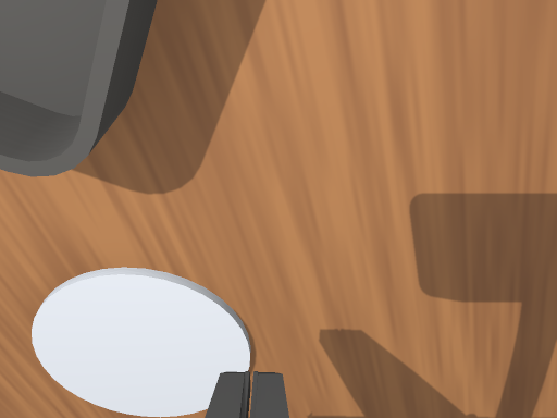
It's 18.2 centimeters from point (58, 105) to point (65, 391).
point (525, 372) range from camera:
25.6 centimeters
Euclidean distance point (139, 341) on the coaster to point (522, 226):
19.2 centimeters
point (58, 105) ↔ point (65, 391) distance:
18.2 centimeters
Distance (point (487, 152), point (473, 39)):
4.6 centimeters
